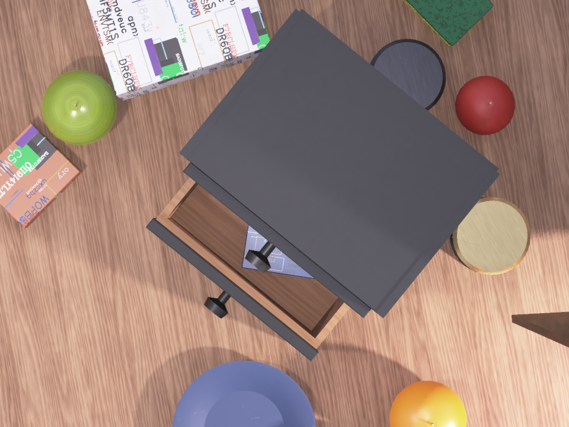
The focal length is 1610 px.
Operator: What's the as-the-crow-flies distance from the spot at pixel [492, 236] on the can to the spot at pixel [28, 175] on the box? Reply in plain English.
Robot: The direct distance between the spot at pixel [492, 236] on the can and the spot at pixel [28, 175] on the box works out to 51 cm.
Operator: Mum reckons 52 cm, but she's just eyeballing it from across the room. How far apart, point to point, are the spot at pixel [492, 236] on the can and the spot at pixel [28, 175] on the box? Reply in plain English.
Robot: In the real scene, the spot at pixel [492, 236] on the can and the spot at pixel [28, 175] on the box are separated by 51 cm, point to point.
